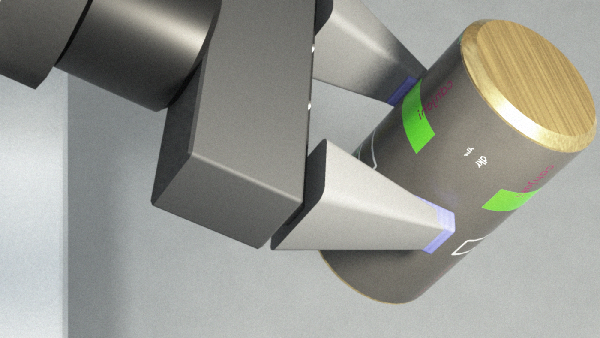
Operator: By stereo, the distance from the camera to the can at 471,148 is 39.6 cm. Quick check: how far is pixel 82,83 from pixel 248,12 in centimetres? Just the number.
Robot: 110.8
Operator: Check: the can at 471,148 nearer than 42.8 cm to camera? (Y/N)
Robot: Y.
